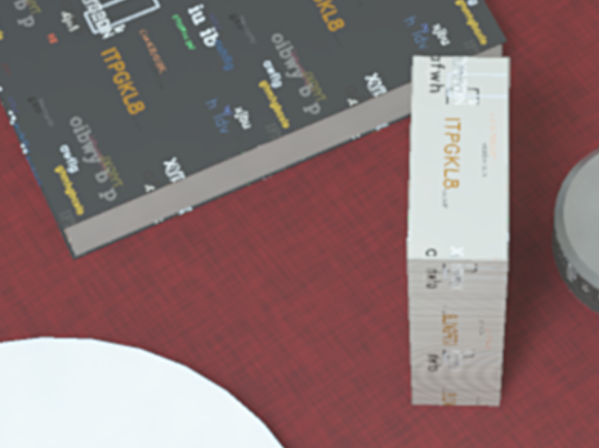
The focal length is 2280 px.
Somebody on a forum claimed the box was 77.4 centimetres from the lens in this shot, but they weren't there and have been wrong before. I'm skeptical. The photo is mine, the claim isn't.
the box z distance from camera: 91.4 centimetres
